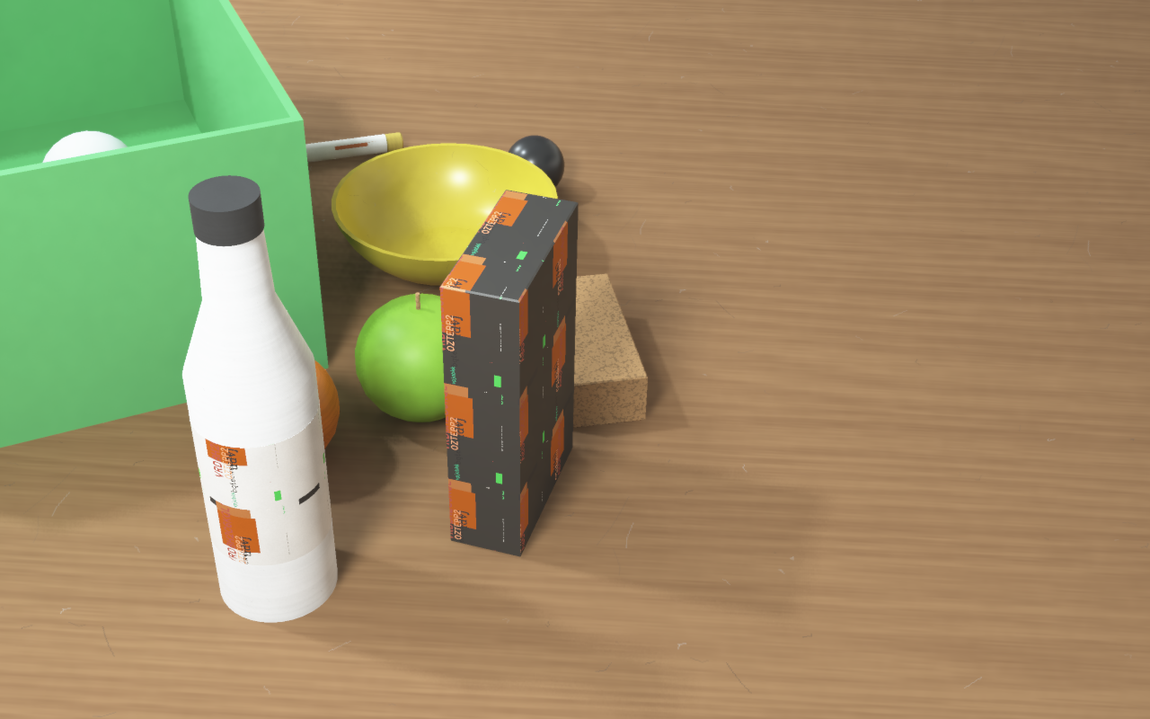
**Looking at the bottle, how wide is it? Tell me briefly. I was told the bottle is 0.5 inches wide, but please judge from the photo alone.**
About 2.3 inches.

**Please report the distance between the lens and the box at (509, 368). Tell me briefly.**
Estimated at 28.2 inches.

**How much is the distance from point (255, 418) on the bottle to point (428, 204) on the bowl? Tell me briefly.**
Approximately 15.8 inches.

